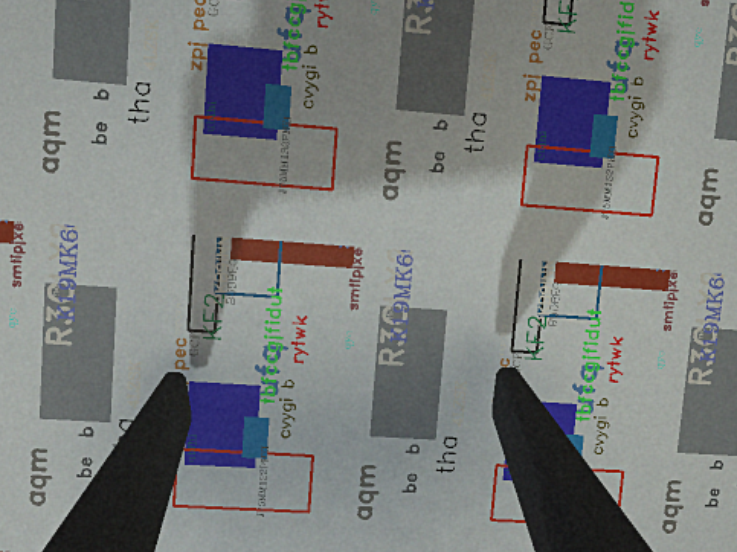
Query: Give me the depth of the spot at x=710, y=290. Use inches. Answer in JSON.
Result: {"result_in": 7.4}
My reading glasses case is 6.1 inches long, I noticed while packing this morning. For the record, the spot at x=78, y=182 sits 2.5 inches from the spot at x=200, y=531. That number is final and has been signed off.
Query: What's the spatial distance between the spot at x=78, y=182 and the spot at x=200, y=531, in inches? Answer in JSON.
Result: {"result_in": 2.5}
